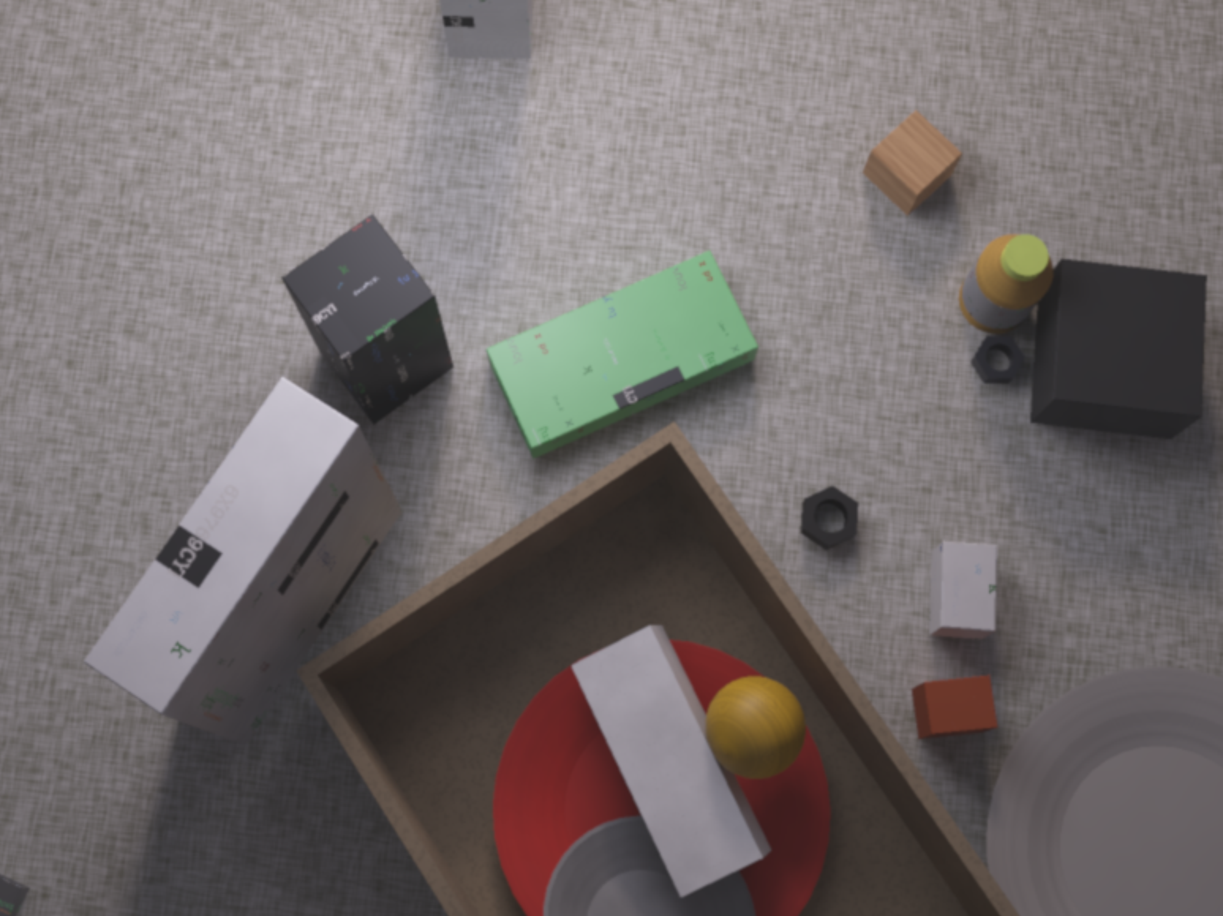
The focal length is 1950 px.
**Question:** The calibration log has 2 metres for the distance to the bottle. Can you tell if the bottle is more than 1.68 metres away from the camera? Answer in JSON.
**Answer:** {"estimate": true}

